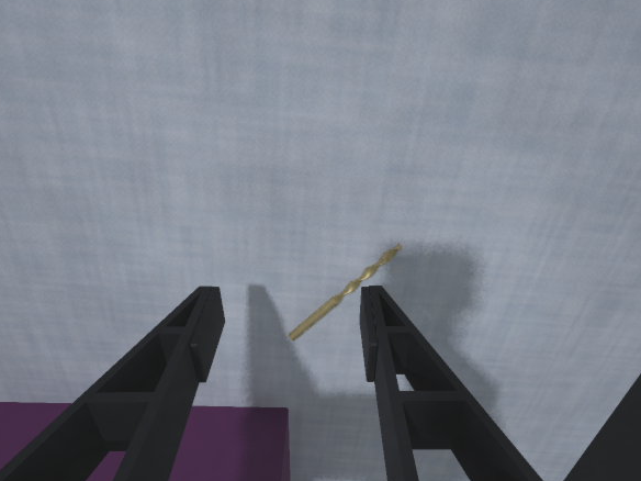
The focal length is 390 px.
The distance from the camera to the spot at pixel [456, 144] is 12.8 centimetres.
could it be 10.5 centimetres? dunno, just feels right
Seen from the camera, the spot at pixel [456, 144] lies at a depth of 12.8 centimetres.
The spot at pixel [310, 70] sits 11.7 centimetres from the camera.
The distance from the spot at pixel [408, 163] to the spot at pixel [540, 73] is 4.7 centimetres.
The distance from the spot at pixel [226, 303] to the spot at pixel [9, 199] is 8.6 centimetres.
